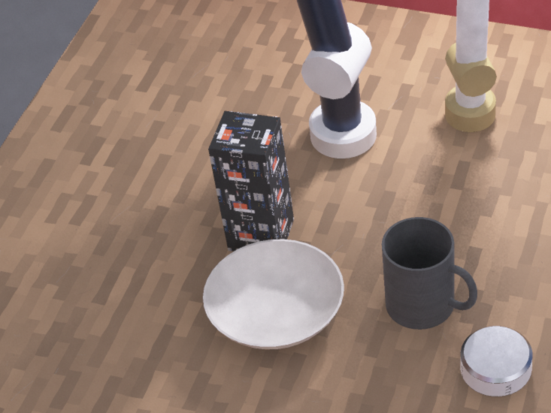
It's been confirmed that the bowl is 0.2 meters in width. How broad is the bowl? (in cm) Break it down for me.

Actual size: about 20.0 cm (given)
There's nothing to calculate: the width is 20.0 cm.
